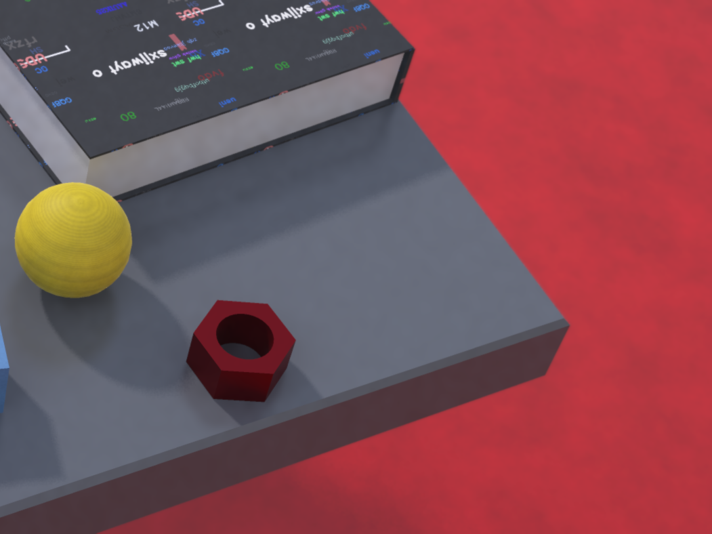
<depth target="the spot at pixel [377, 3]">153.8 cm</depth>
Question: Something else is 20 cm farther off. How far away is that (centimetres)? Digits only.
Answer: 173.8

